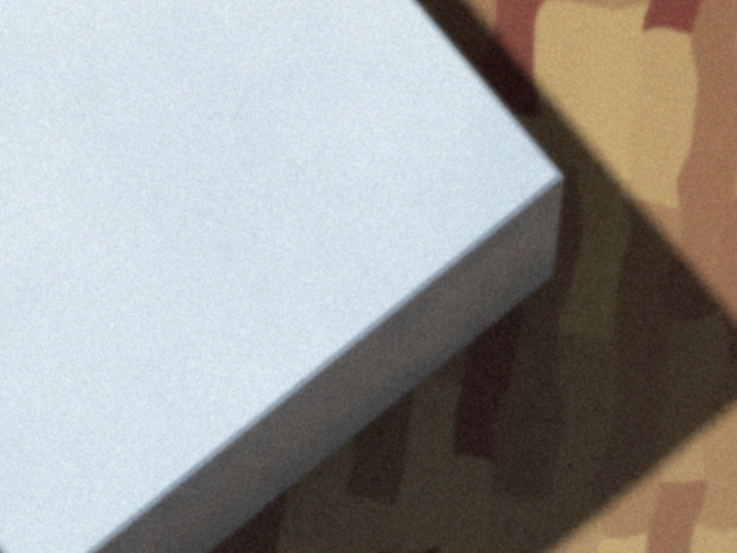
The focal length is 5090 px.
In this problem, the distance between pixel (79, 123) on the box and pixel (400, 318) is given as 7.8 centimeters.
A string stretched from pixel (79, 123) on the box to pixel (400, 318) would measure 7.8 centimeters.
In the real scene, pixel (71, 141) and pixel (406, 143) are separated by 6.9 centimeters, point to point.
